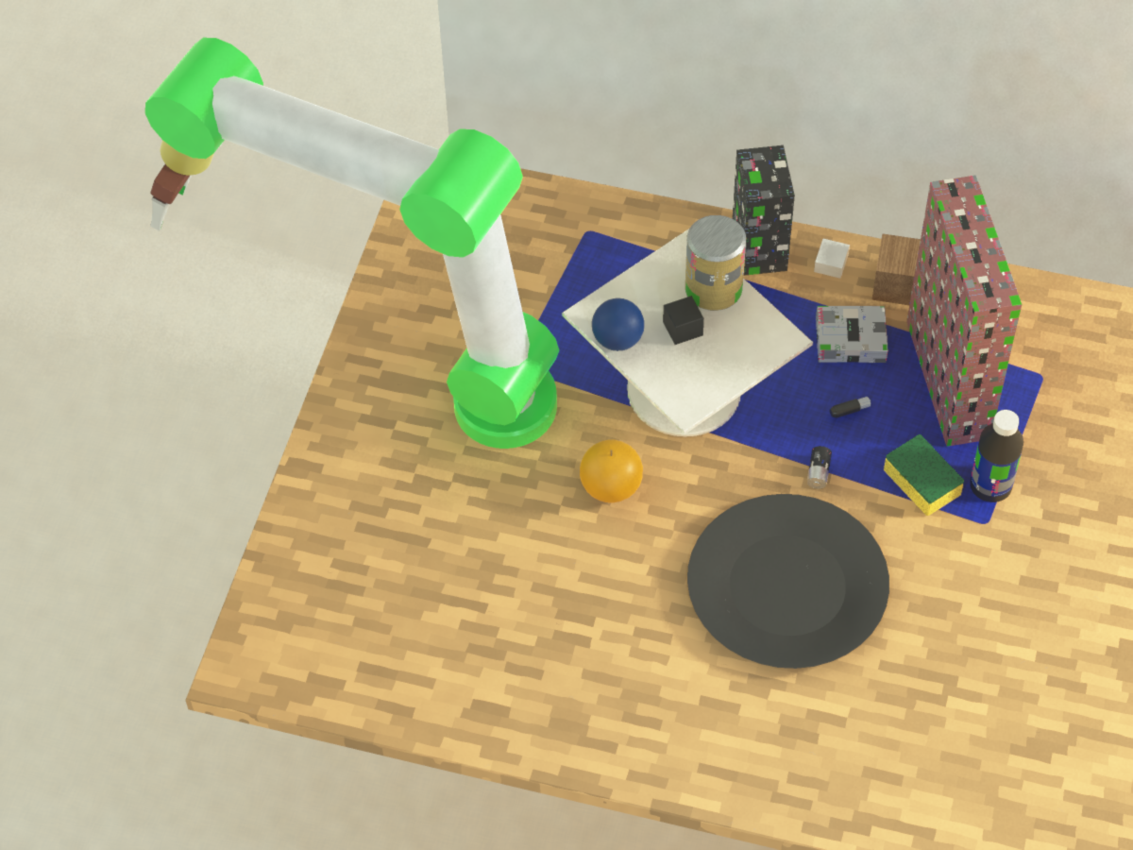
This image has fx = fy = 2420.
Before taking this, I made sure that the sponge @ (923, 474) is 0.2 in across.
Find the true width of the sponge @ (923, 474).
It looks closer to 0.2 ft, so I'd double-check that 0.2 in.
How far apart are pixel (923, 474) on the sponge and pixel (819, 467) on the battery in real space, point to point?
0.4 ft.
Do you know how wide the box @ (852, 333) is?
0.3 ft.
